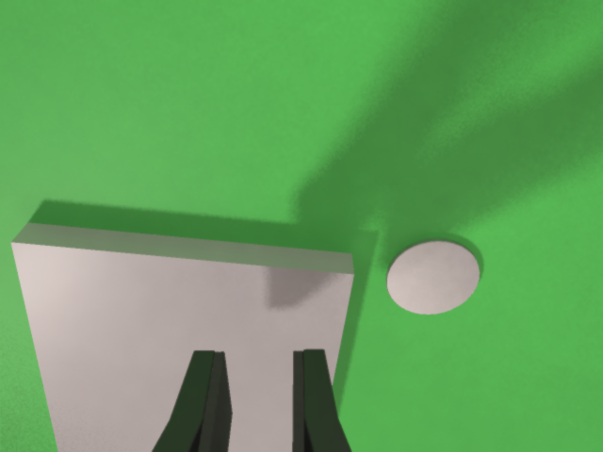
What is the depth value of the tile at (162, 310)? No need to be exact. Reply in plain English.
Close to 15 centimeters.

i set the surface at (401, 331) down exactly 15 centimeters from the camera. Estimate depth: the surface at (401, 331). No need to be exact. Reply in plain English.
You said it's 15 centimeters.

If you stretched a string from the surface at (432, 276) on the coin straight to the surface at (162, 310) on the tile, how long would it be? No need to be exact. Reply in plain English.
Straight line: 7 centimeters.

